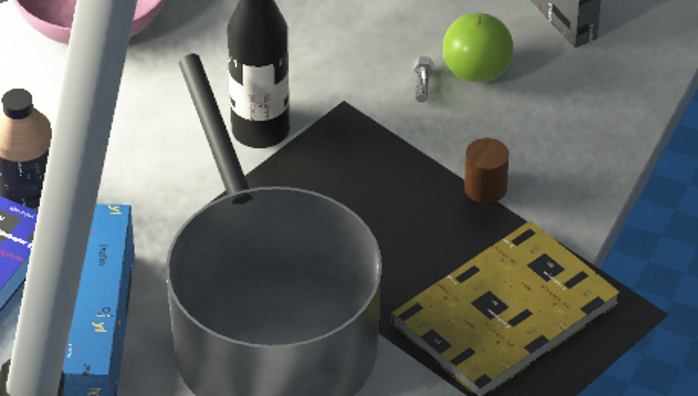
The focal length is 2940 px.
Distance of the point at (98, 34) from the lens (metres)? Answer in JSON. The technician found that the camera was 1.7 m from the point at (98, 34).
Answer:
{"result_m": 1.7}
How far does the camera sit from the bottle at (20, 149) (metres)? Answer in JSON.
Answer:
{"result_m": 2.22}
